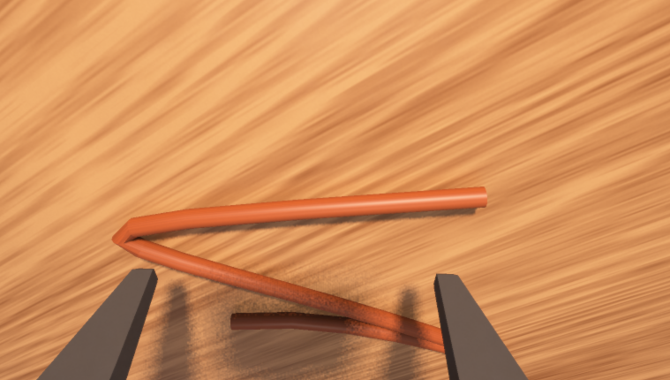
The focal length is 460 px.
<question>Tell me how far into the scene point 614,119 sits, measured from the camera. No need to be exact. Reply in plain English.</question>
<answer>The scene depth at point 614,119 is 13 centimetres.</answer>
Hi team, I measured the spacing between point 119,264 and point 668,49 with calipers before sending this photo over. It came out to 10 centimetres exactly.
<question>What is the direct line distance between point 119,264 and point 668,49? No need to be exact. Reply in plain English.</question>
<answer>Between point 119,264 and point 668,49, the distance is 10 centimetres.</answer>
